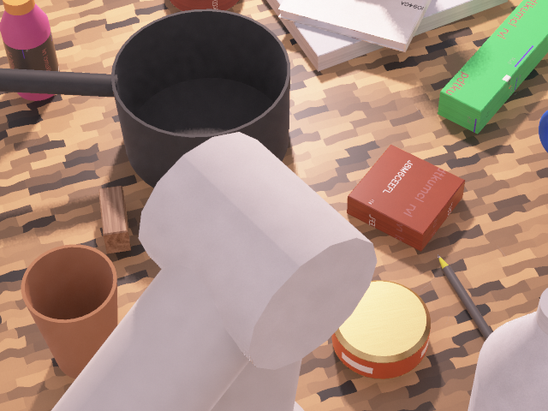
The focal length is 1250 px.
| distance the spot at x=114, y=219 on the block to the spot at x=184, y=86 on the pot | 20.4 centimetres |
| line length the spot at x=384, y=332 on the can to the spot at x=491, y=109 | 30 centimetres |
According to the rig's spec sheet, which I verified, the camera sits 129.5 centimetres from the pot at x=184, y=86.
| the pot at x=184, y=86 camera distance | 129.5 centimetres |
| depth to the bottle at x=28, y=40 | 122.7 centimetres |
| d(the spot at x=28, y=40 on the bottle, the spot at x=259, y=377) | 60.9 centimetres |
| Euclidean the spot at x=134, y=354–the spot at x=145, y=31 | 60.7 centimetres |
